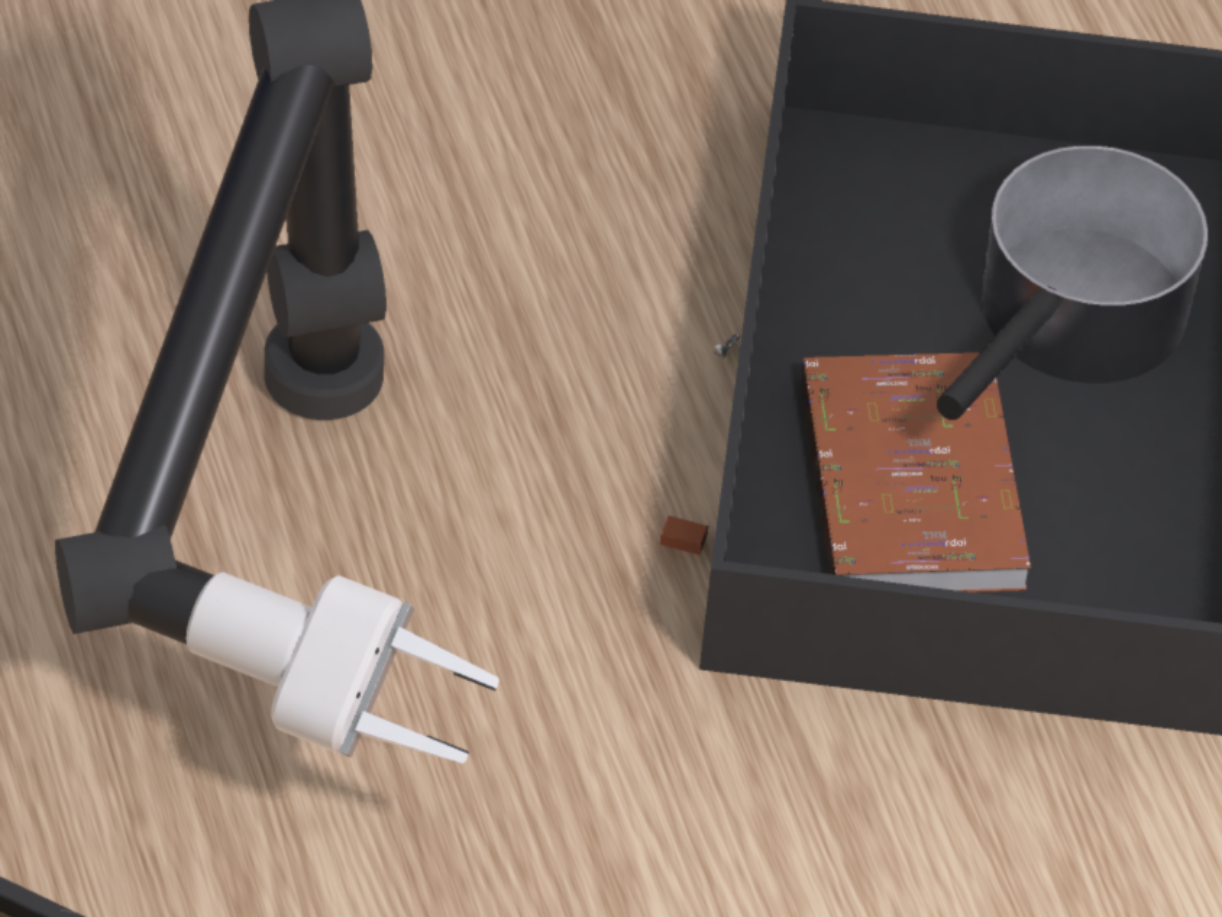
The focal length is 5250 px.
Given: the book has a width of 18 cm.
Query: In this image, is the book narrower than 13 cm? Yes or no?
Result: No
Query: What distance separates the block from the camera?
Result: 467 cm
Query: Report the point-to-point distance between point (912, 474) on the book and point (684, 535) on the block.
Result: 22 cm
